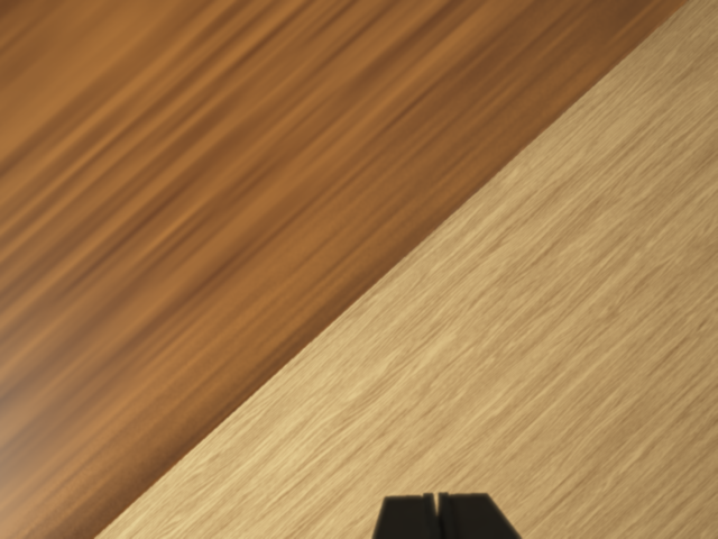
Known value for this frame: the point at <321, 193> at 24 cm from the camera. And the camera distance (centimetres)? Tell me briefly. 24 cm, as you mentioned.
